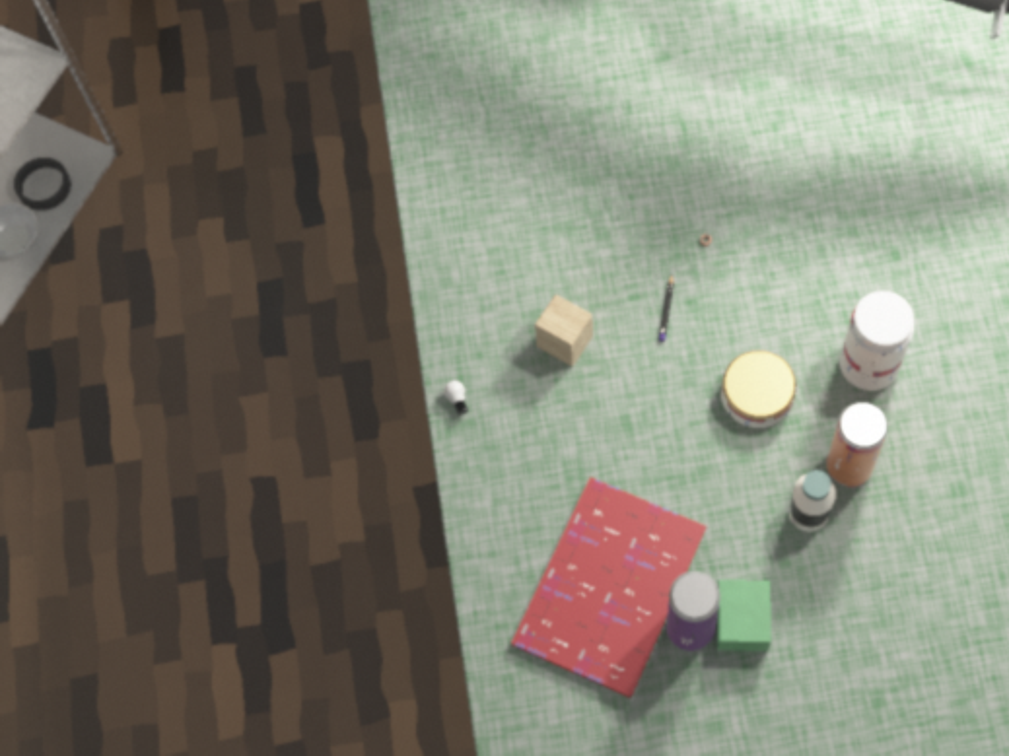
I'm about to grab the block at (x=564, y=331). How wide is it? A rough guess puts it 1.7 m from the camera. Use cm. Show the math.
Depth ≈ 210.3 cm
Edge pixels: (541, 318), (587, 343)
Size in pixels = sqrt((587 - 541)^2 + (343 - 318)^2) = 52 px
Focal length ≈ 1840 px
True size = depth * size in pixels / focal length = 210.3 * 52 / 1840 = 5.9 cm
